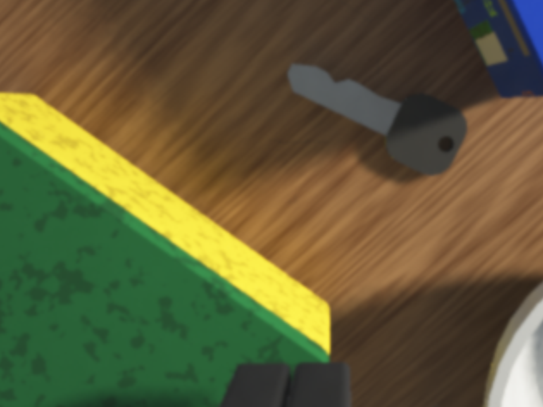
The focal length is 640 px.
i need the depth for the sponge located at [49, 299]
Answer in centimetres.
13.5 cm

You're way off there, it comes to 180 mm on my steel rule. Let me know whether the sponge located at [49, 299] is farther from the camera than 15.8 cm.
yes

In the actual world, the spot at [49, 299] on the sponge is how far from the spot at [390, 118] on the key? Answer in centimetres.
11.7 cm

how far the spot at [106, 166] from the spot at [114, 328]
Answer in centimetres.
5.2 cm

